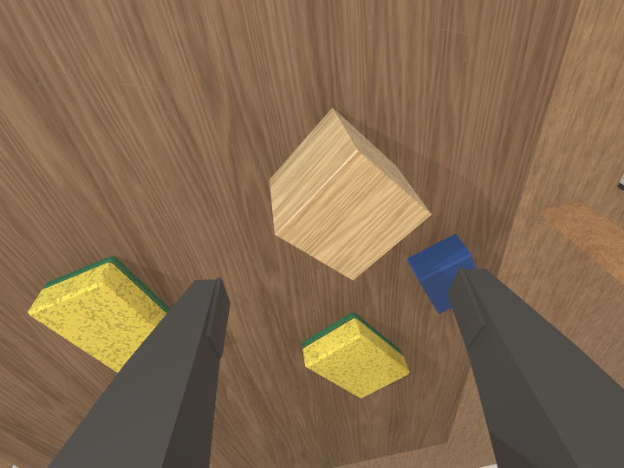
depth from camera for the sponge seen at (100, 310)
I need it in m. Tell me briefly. Measured from the camera, the sponge seen at (100, 310) is 0.231 meters away.
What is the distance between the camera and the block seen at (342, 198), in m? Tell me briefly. The block seen at (342, 198) sits 0.167 meters from the camera.
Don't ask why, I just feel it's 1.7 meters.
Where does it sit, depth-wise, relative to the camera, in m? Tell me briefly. In camera coordinates, the block seen at (342, 198) has a depth of 0.167 meters.
